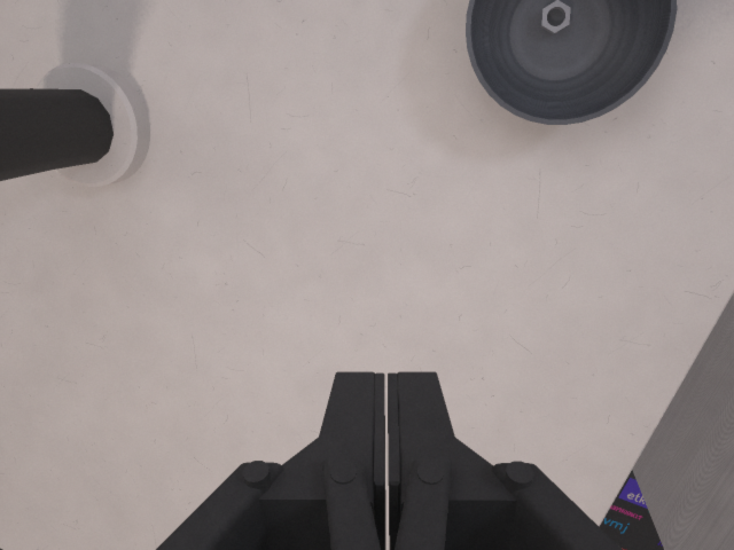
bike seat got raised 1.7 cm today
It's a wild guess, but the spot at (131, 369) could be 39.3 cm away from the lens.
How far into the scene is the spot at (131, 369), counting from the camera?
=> 49.3 cm.
